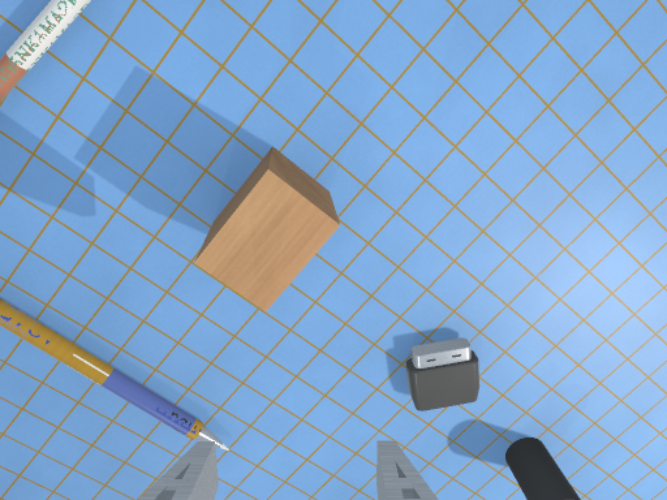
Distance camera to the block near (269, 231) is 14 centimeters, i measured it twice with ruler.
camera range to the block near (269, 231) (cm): 14
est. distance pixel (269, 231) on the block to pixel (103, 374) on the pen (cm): 10
